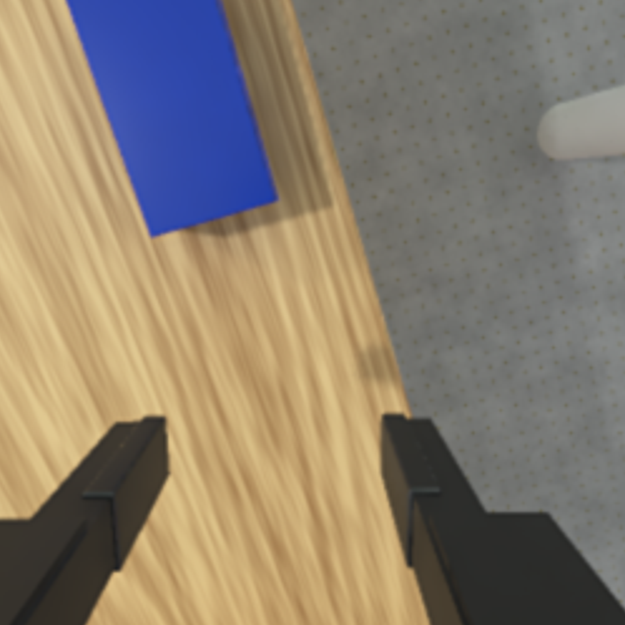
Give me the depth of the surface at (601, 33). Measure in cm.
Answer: About 79.5 cm.
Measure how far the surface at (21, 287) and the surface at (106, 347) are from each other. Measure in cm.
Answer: approx 5.2 cm
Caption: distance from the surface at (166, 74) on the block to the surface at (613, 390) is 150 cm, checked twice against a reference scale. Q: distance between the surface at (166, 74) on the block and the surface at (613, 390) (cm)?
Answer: It comes to 150 cm.
